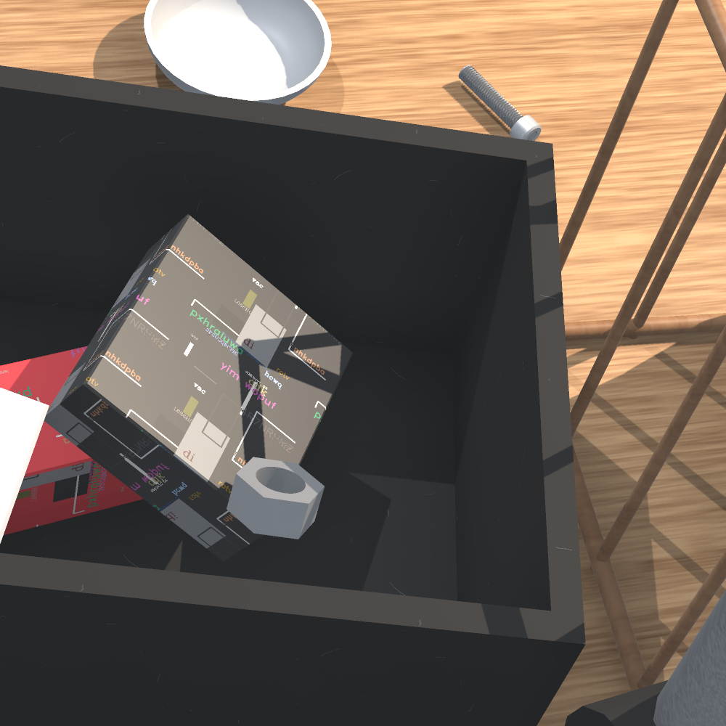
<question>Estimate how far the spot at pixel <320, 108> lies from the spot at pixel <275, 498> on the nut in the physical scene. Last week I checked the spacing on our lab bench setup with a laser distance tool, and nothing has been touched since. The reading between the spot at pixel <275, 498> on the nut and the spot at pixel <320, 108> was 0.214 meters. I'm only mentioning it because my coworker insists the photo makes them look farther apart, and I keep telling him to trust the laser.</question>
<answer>0.214 meters</answer>
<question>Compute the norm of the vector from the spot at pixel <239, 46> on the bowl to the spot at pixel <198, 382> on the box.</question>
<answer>About 0.193 meters</answer>
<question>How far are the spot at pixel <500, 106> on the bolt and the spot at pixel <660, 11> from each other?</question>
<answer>About 0.164 meters</answer>
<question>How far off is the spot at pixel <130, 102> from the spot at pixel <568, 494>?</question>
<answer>About 0.155 meters</answer>
